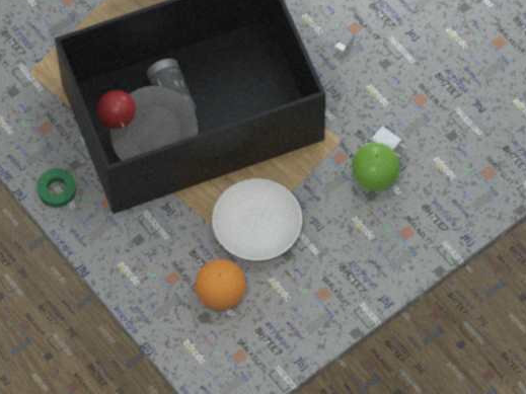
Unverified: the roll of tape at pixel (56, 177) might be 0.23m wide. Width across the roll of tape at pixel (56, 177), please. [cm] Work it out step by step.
Depth ≈ 439.2 cm
Endpoints: (36, 187), (75, 187)
Size in the image = 75 - 36 = 39 px
Focal length ≈ 2630 px
Actual size = depth × size in the image / focal length = 439.2 × 39 / 2630 = 6.5 cm
